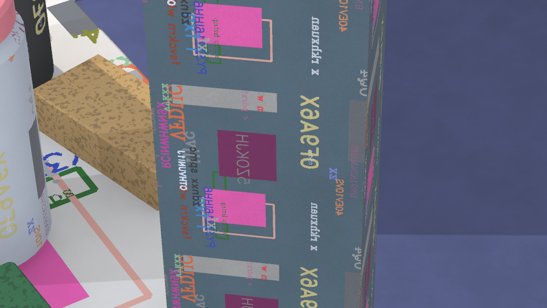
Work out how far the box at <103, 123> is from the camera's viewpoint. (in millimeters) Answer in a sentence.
That's 730mm.
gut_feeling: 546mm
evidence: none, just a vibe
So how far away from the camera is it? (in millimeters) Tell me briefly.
Roughly 730mm from the viewpoint.
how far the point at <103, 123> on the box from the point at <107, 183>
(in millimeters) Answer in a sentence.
I'd say 30mm.
